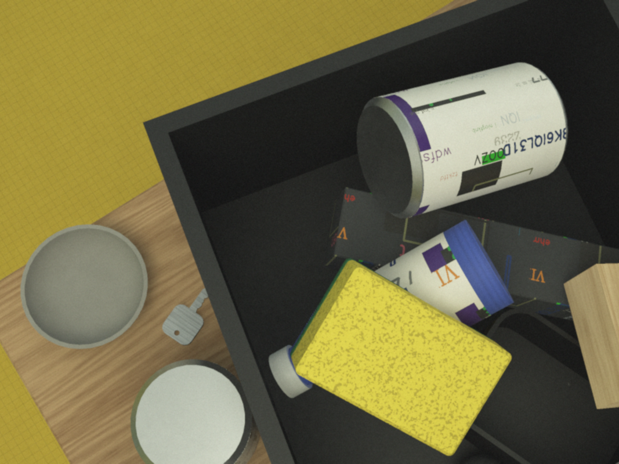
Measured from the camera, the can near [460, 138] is 501 mm away.
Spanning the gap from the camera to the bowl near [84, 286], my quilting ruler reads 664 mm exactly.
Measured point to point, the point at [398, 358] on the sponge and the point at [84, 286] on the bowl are 286 mm apart.
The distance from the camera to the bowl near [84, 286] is 664 mm.
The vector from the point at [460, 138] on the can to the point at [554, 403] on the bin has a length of 243 mm.
